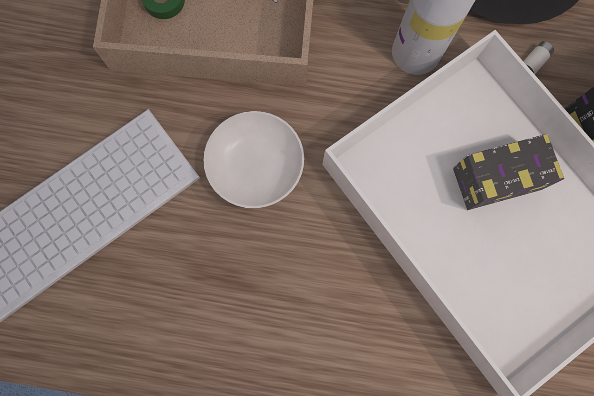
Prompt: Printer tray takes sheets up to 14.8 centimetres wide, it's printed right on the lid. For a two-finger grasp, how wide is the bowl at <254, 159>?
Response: ~14.2 centimetres

